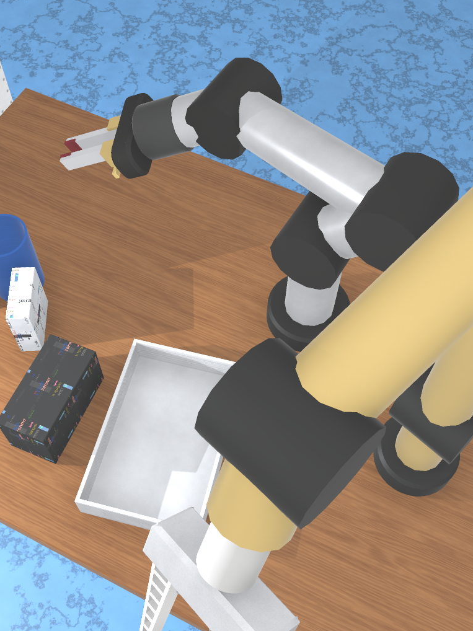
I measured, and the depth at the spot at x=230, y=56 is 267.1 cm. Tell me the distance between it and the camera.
267.1 cm.
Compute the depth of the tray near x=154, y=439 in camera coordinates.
110.7 cm.
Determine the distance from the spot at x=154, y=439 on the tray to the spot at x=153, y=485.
6.9 cm.
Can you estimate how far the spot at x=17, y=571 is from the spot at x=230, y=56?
182.4 cm.
